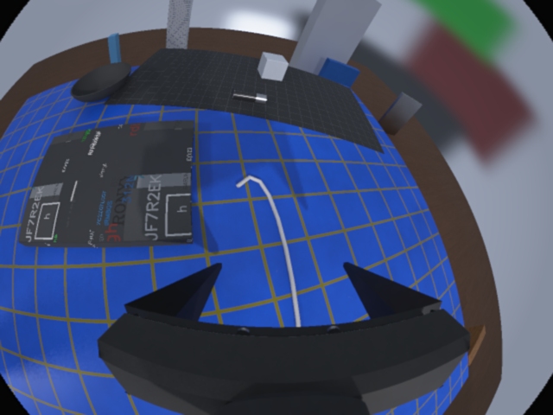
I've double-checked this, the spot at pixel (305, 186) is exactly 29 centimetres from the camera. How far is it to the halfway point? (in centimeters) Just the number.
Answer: 14.5
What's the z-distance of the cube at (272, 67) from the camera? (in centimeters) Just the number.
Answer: 38.8
